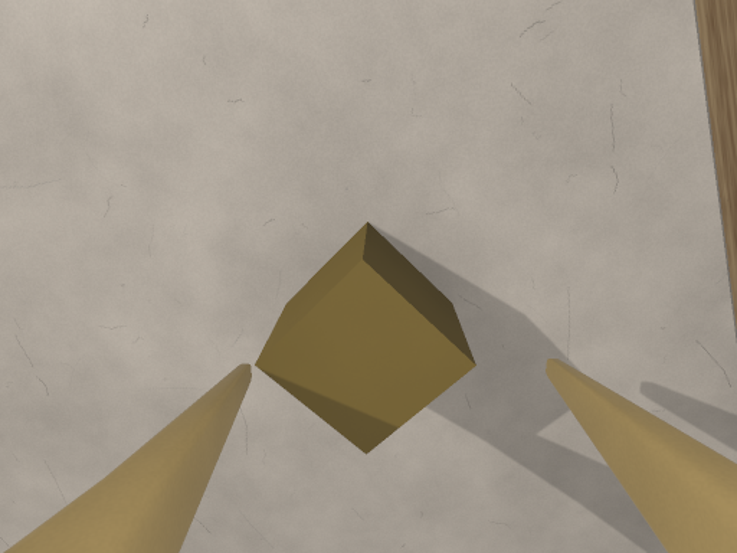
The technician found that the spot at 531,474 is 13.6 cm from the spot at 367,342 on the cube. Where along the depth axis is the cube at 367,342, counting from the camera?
13.6 cm
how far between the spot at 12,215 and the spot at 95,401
9 cm
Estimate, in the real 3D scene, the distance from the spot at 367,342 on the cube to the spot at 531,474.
13.6 cm
